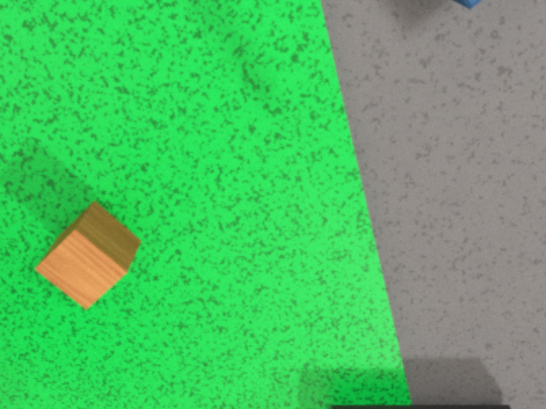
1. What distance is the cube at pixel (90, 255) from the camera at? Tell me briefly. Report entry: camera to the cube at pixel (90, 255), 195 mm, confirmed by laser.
That's 195 mm.
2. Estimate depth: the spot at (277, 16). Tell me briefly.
The camera is 184 mm from the spot at (277, 16).
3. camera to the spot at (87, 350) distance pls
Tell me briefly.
The depth is 238 mm.
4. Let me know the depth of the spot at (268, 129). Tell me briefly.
199 mm from the camera.
